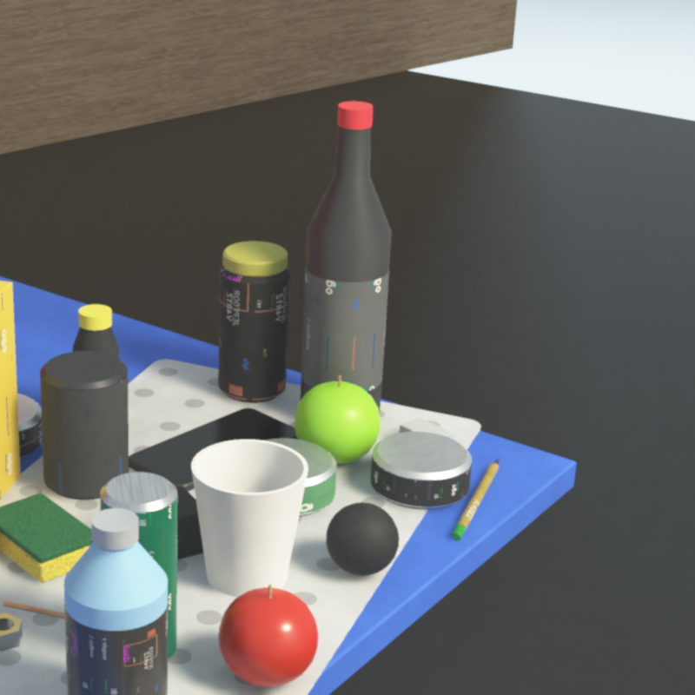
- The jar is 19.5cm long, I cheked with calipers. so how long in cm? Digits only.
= 19.5
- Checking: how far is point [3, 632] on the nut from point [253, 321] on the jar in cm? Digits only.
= 57.3
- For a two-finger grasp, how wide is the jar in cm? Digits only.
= 8.2
